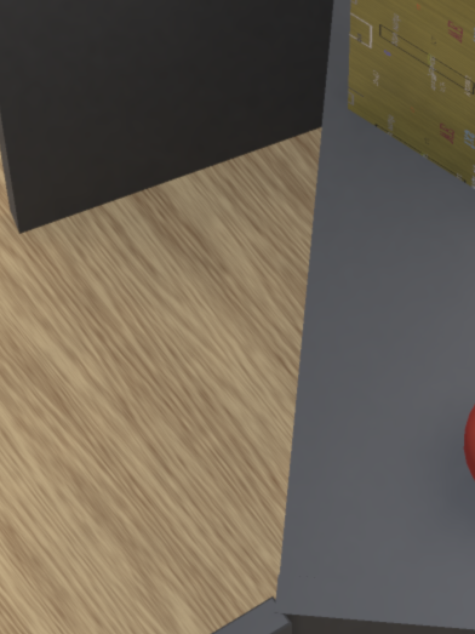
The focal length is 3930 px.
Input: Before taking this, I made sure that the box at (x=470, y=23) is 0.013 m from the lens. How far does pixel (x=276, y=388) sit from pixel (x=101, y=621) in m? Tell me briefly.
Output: About 0.14 m apart.
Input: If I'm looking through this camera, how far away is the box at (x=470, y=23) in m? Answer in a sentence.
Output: That 0.013 m doesn't fit this picture. I'd estimate 1.5 m.
